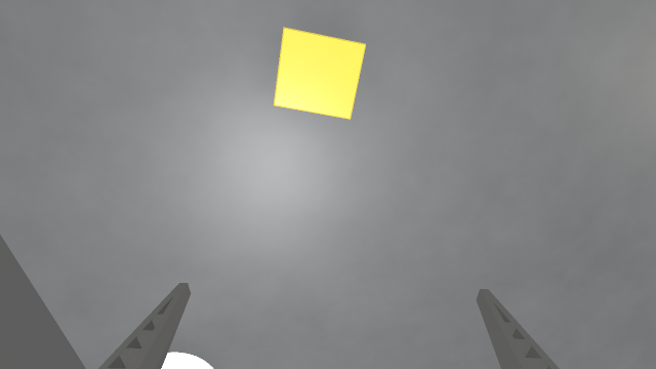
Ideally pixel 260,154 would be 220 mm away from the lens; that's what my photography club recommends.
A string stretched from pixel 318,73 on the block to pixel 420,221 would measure 170 mm.
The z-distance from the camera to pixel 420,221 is 325 mm.
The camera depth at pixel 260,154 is 295 mm.
